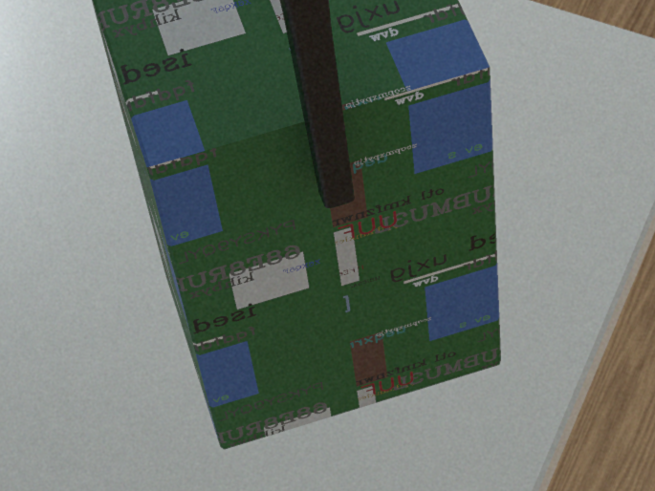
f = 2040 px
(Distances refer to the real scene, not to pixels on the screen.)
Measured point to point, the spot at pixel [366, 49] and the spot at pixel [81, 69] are 442 millimeters apart.
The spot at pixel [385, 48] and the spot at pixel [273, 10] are 29 millimeters apart.
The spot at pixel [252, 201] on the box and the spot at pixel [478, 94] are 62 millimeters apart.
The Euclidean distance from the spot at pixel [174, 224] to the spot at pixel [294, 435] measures 350 millimeters.
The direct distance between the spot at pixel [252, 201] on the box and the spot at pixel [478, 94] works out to 62 millimeters.
